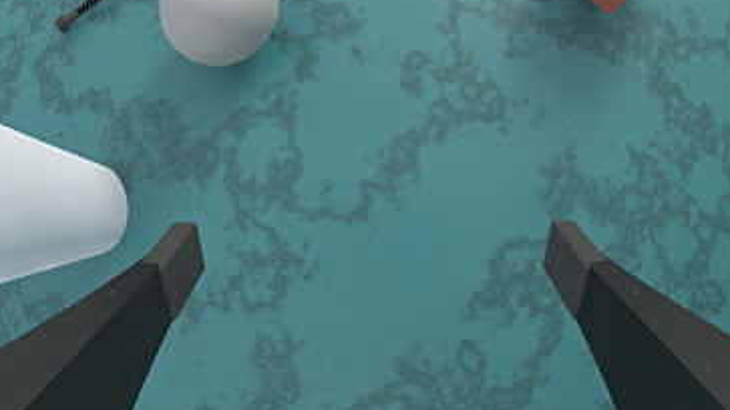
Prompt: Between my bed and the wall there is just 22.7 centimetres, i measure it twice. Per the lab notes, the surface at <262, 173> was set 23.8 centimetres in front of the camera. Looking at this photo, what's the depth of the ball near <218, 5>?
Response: That's 18 centimetres.

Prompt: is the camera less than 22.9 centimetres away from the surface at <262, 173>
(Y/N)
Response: N

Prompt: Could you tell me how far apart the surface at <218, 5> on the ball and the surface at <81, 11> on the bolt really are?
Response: It comes to 15.1 centimetres.

